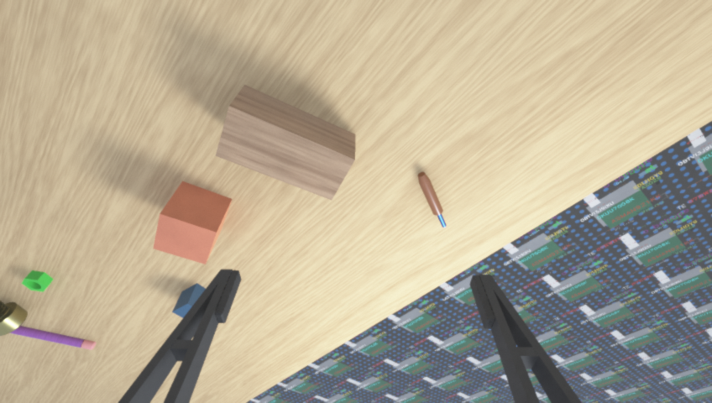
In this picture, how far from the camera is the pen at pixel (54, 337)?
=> 40.4 cm
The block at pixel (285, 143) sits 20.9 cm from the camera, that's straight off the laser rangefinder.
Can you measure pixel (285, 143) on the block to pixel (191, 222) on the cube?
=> 9.7 cm
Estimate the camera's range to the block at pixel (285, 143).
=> 20.9 cm
